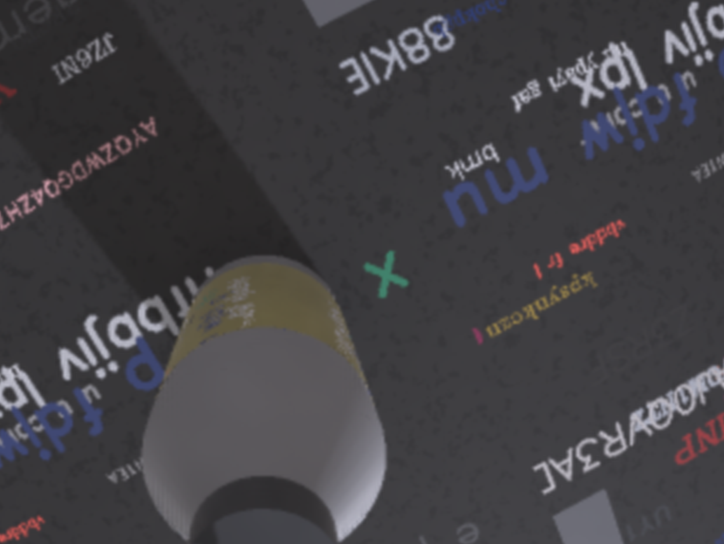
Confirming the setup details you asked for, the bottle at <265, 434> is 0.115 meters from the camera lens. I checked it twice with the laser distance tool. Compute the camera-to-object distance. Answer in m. 0.115 meters.
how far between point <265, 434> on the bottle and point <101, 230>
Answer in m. 0.11 meters.
